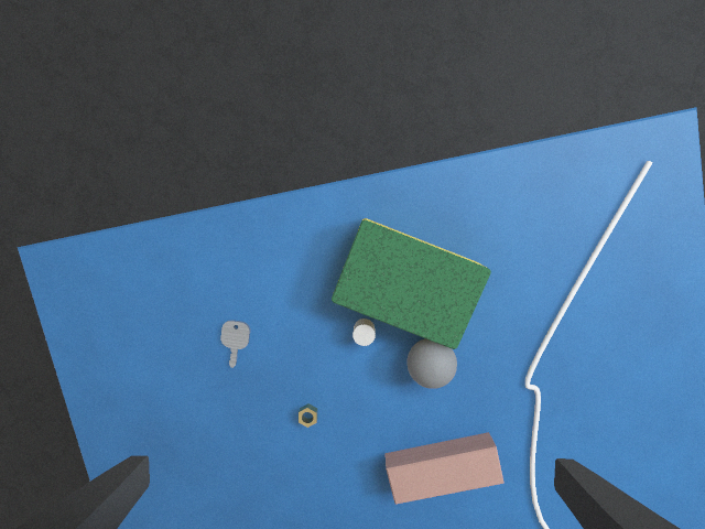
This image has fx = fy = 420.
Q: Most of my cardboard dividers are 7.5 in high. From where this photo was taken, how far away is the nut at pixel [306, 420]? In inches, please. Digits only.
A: 14.7
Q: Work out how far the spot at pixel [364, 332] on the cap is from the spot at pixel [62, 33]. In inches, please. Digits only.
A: 41.4
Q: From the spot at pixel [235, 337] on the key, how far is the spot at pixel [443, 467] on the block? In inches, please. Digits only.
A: 8.2
